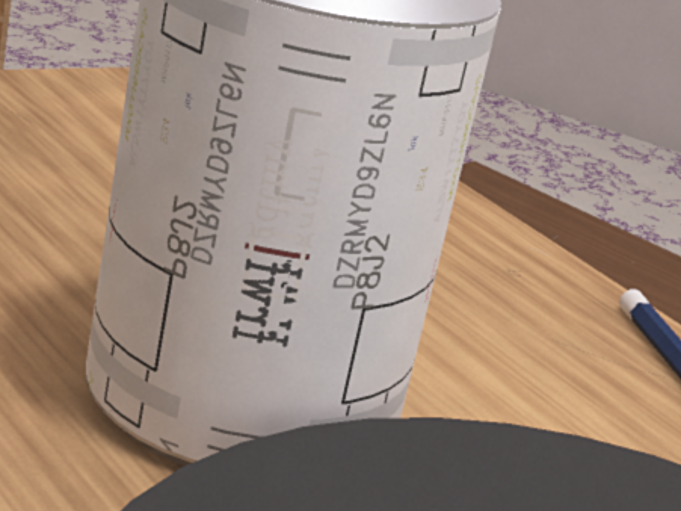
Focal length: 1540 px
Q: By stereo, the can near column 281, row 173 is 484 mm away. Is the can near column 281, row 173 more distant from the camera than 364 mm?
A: Yes
